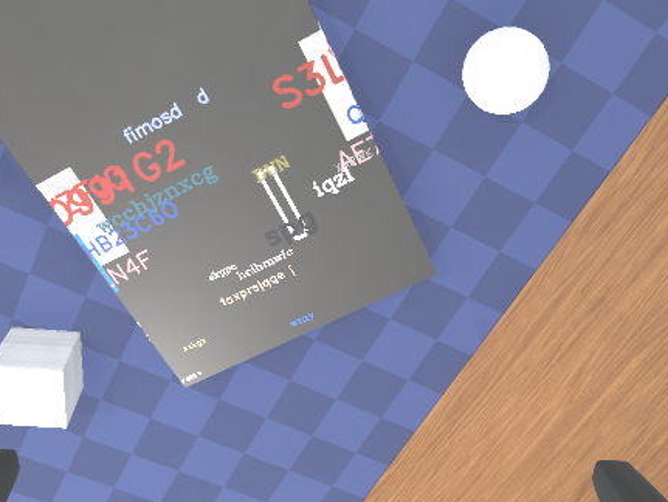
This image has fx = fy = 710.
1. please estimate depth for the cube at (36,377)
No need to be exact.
0.38 m
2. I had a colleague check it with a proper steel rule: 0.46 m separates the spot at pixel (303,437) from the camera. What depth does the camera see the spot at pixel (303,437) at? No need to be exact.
0.46 m
